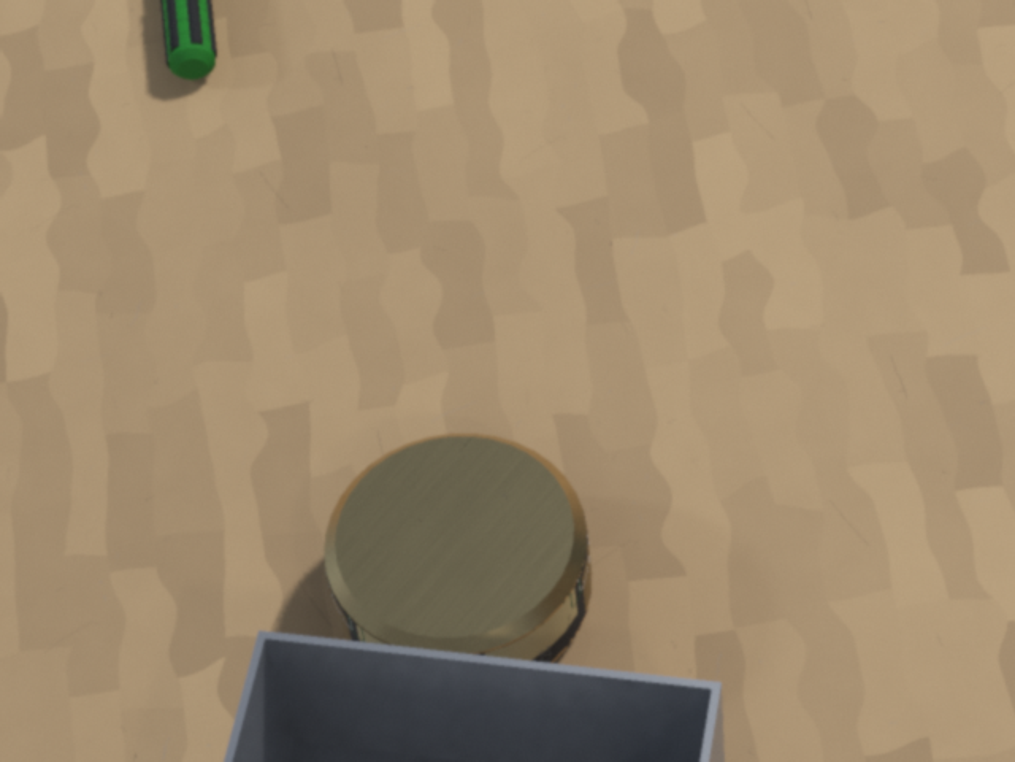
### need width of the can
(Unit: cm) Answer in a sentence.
It's about 8.5 cm across.

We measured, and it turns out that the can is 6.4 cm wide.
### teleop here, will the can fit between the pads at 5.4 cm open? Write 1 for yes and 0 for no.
0

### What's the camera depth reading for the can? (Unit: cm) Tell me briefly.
Depth: 70.6 cm.

